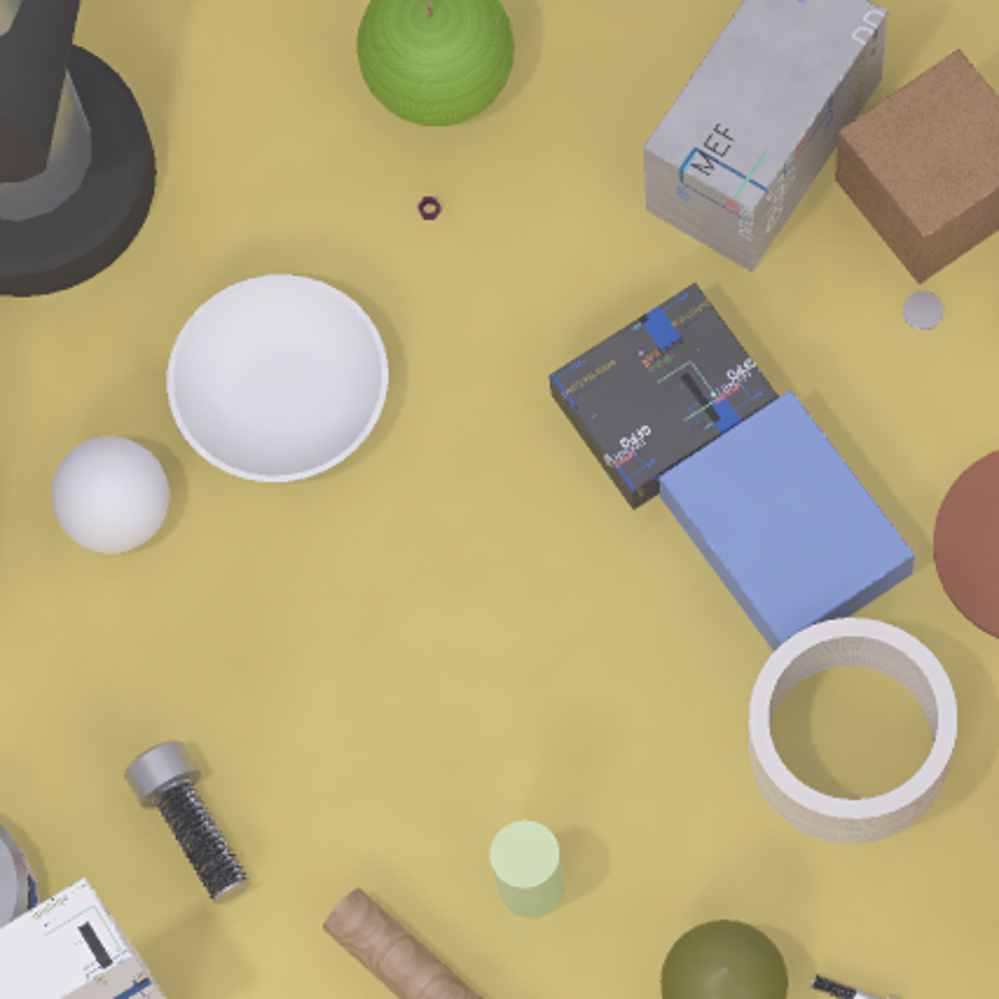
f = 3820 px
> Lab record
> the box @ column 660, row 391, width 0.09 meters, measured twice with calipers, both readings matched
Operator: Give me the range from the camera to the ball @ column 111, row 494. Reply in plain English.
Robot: The depth is 1.81 meters.
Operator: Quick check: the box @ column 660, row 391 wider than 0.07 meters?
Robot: Yes
